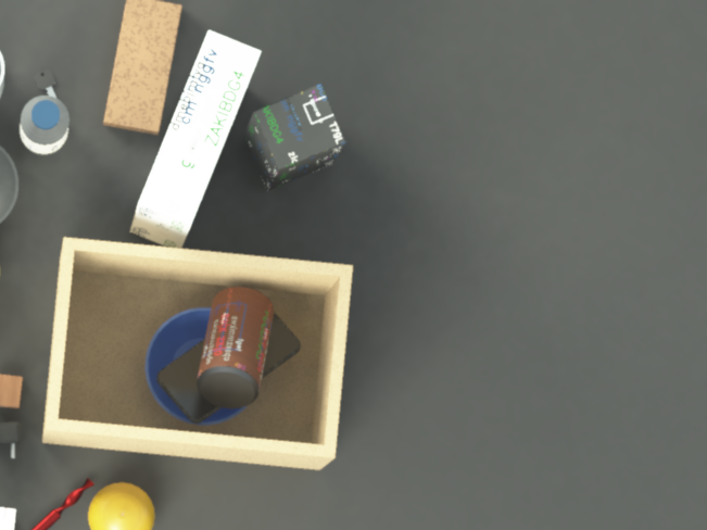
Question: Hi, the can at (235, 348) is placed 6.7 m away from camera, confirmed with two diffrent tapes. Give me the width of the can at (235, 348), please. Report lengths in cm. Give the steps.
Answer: Distance ~ 670.0 cm (as stated)
Endpoints: (204, 341), (265, 353)
Size in pixels = sqrt((265 - 204)**2 + (353 - 341)**2) = 62 px
Focal length ~ 4850 px
Real size = distance * size in pixels / focal length = 670.0 * 62 / 4850 = 8.6 cm
